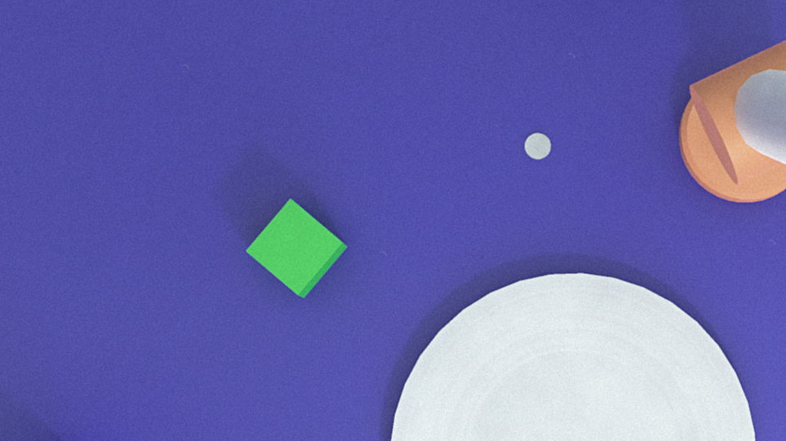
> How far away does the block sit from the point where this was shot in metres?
1.85
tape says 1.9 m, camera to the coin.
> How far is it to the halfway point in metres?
0.95
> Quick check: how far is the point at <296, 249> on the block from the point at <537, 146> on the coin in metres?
0.2
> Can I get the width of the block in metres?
0.05
